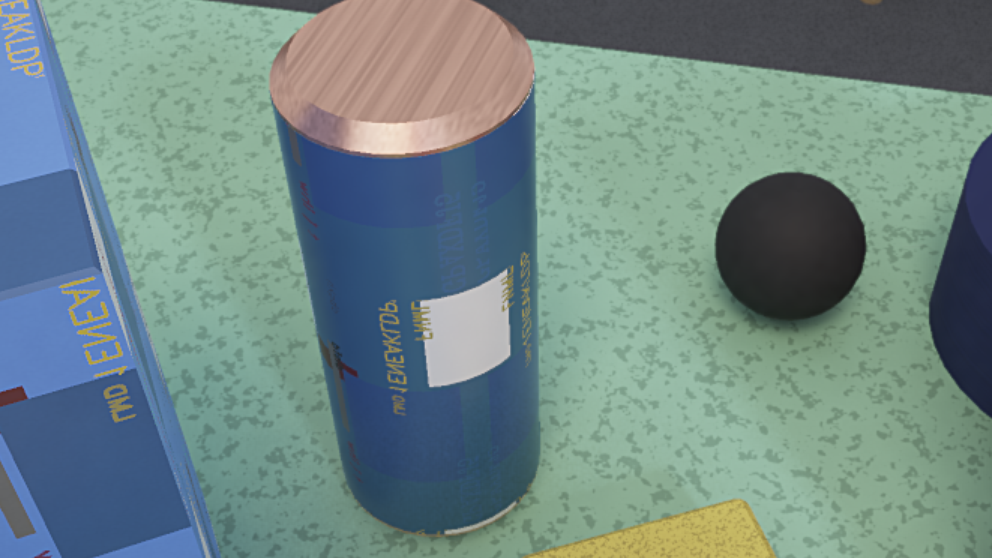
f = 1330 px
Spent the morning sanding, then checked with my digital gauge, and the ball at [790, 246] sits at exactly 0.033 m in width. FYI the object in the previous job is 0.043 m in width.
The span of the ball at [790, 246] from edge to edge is 0.033 m.
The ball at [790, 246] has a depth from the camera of 0.289 m.
